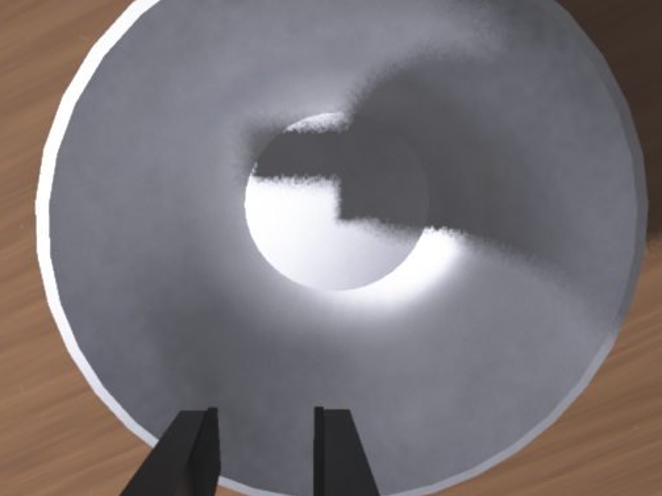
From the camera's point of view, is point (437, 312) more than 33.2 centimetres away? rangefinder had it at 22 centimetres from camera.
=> no
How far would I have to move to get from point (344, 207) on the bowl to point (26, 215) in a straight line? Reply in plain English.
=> The Euclidean distance from point (344, 207) on the bowl to point (26, 215) measures 11.4 centimetres.
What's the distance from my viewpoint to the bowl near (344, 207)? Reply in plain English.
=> In camera coordinates, the bowl near (344, 207) has a depth of 21.6 centimetres.
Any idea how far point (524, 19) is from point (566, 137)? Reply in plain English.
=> As the crow flies, point (524, 19) to point (566, 137) is 4 centimetres.
